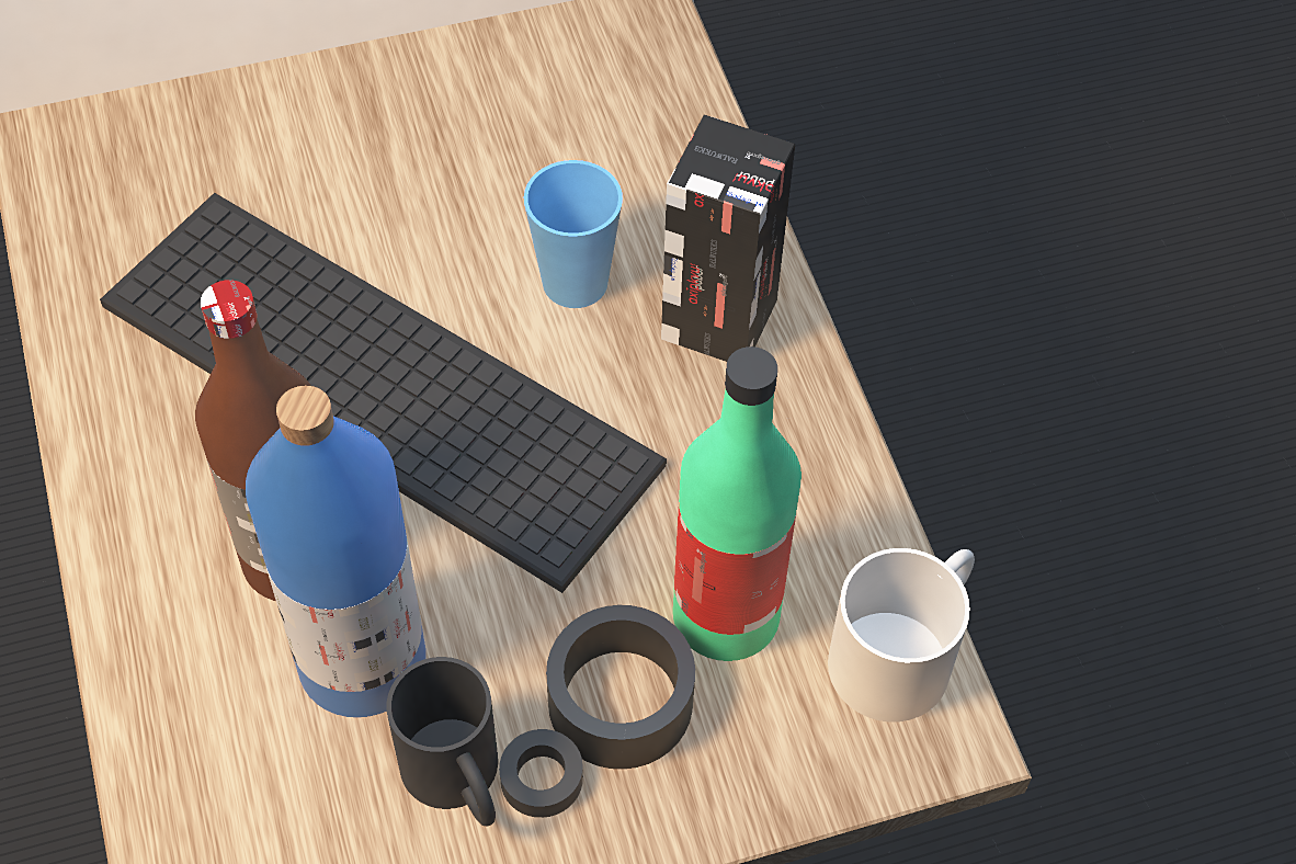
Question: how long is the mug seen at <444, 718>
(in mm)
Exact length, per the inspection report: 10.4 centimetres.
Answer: 104 mm

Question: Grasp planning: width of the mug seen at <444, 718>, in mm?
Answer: Roughly 62 mm

